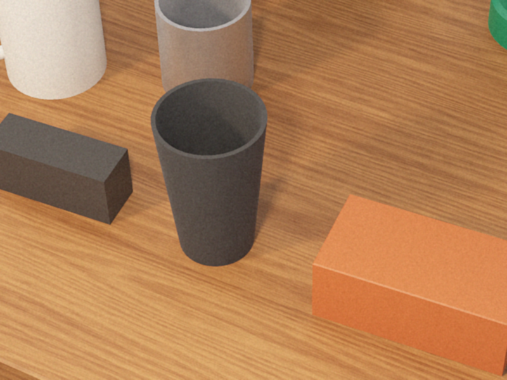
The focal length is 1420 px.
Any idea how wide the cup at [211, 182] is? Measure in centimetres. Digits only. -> 6.5
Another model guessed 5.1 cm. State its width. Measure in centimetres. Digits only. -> 6.5
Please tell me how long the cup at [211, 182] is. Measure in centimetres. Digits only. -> 12.8
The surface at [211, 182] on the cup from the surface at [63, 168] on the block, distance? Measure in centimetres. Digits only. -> 13.1
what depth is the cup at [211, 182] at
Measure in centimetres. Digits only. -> 88.5
